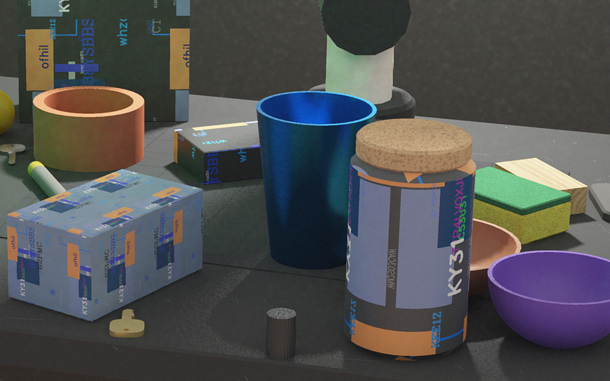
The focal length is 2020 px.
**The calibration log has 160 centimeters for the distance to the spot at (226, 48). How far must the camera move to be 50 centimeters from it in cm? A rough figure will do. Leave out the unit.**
110

